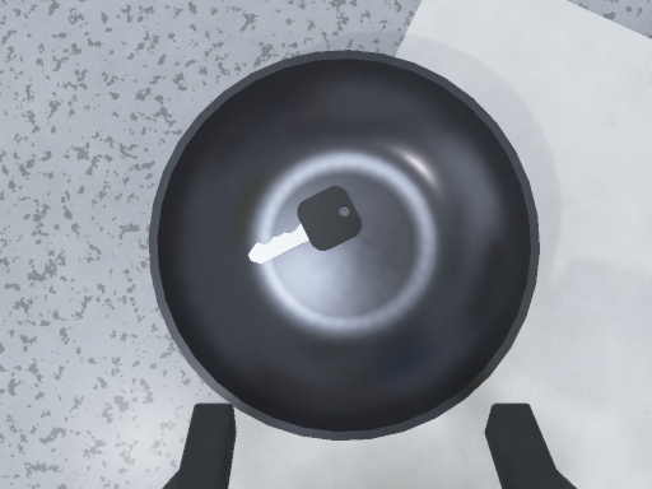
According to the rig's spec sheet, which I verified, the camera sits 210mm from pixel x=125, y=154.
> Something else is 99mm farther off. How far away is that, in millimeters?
309
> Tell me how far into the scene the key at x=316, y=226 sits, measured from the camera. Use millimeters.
198
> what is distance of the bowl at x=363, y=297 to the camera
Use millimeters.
200
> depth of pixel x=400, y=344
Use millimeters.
196
